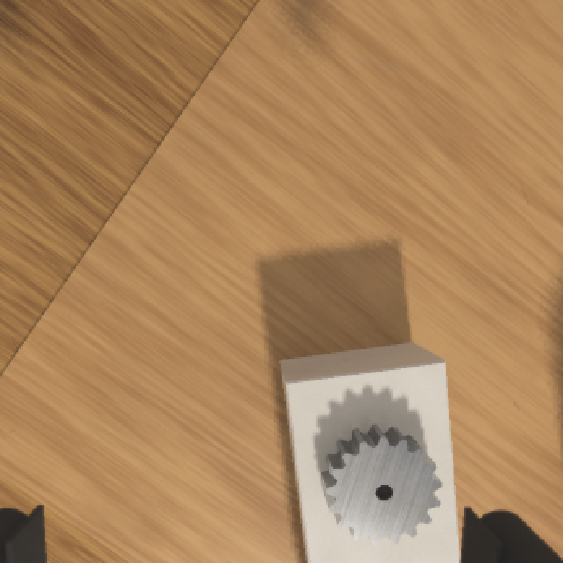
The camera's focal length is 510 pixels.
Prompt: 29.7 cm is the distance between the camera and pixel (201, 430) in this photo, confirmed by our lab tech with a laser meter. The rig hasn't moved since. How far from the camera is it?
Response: 29.7 cm

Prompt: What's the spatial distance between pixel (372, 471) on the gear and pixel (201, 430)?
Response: 11.3 cm

